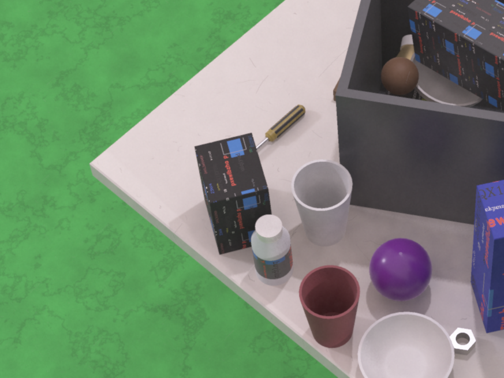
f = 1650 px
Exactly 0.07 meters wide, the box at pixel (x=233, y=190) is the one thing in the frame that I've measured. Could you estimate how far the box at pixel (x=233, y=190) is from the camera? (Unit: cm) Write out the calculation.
True size ≈ 7.0 cm (your figure)
Edge pixels: (204, 201), (267, 185)
Size in pixels = √((267 − 204)² + (201 − 185)²) = 65 px
Depth = focal length × true size ÷ size in pixels = 1650 × 7.0 ÷ 65 = 177.7 cm
